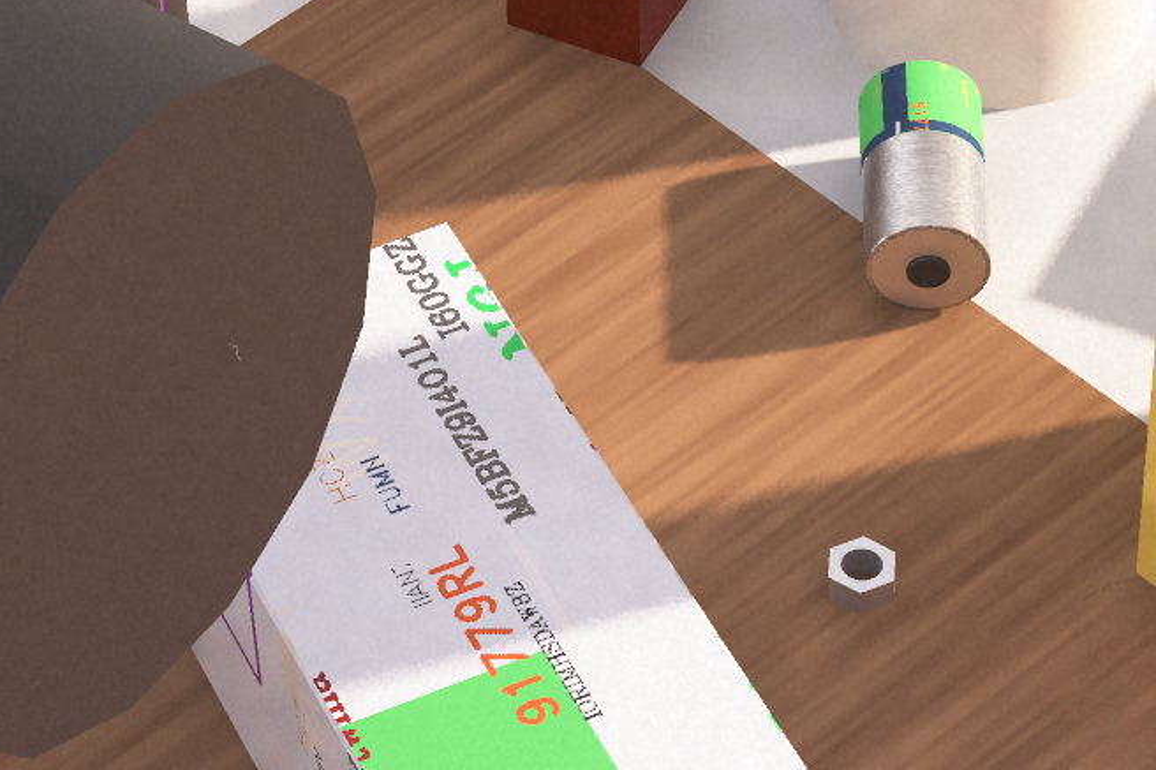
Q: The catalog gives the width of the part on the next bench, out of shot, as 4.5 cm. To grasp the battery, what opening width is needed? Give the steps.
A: Distance ~ 98.6 cm
Endpoints: (861, 189), (986, 181)
Span in the image = sqrt((986 - 861)**2 + (189 - 181)**2) = 125 px
Focal length ~ 4700 px
Actual span = distance * span in the image / focal length = 98.6 * 125 / 4700 = 2.6 cm
